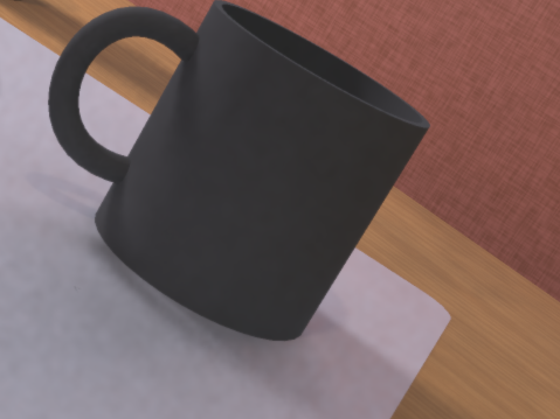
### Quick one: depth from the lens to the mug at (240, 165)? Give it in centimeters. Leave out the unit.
36.3

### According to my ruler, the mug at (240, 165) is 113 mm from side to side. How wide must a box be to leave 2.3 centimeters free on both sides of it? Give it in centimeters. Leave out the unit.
15.9

